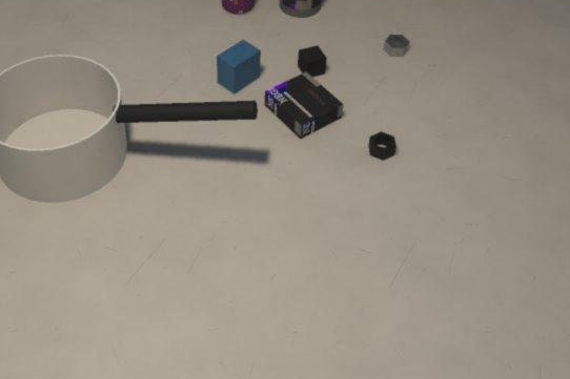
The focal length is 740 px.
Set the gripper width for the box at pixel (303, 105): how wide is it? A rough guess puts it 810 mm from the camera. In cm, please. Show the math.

Distance ≈ 100.2 cm
Endpoints: (281, 83), (326, 125)
Size in the image = √((326 − 281)² + (125 − 83)²) = 62 px
Actual size = distance × size in the image / focal length = 100.2 × 62 / 740 = 8.4 cm
